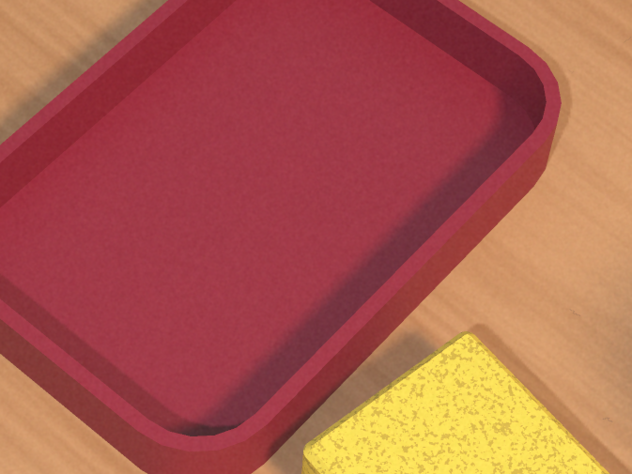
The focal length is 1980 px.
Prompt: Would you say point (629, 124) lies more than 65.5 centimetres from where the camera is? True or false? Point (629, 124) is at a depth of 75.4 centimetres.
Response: True.

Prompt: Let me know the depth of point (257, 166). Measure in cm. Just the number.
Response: 73.2

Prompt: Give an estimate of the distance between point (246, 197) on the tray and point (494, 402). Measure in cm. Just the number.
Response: 13

